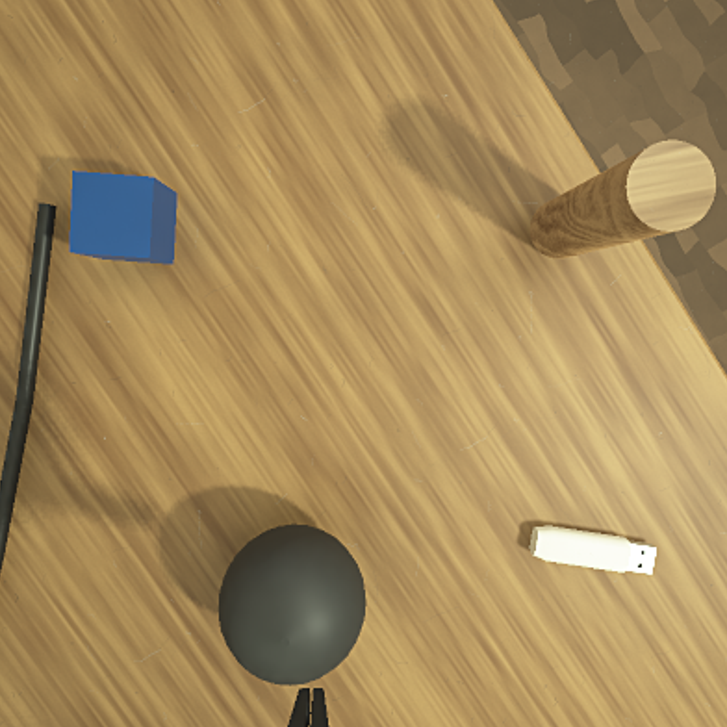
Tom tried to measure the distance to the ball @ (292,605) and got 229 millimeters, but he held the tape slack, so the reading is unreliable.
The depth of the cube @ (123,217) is 213 millimeters.
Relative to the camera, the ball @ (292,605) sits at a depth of 203 millimeters.
